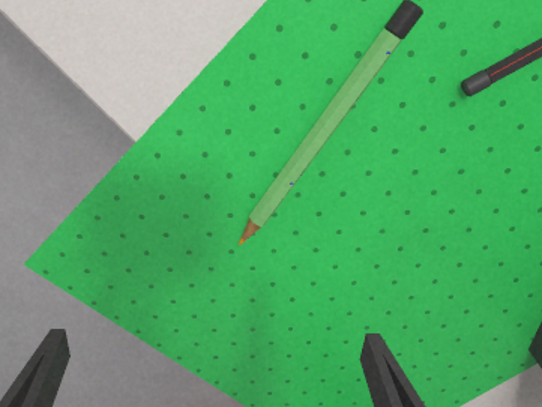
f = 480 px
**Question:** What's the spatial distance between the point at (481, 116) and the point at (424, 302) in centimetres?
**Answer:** 11.4 cm

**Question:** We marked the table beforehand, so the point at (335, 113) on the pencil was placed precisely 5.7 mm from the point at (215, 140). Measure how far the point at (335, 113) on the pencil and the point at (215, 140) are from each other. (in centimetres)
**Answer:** I think there's been a mix-up: it looks like 5.7 cm, not 5.7 mm.

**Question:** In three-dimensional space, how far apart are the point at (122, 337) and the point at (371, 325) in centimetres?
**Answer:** 112 cm

